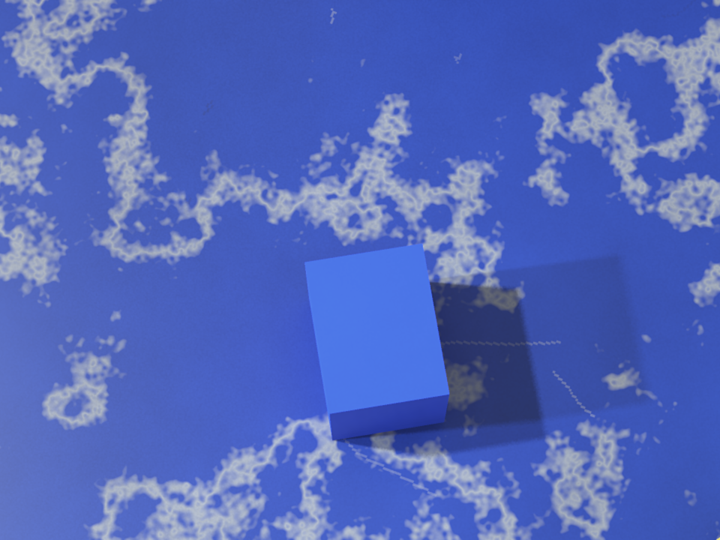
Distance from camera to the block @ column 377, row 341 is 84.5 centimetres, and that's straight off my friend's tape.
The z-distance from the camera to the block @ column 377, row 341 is 84.5 centimetres.
